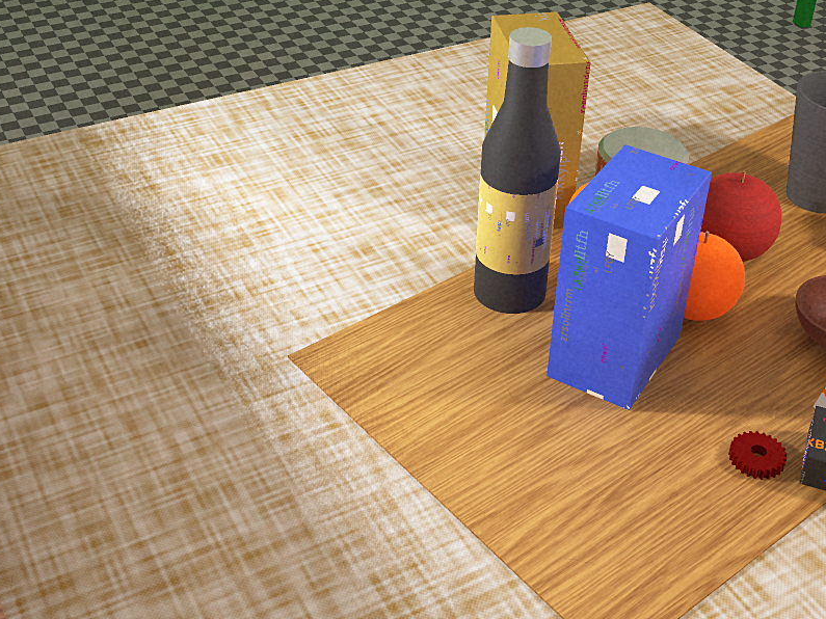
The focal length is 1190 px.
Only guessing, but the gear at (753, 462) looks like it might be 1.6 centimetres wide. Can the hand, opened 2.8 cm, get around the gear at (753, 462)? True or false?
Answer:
false
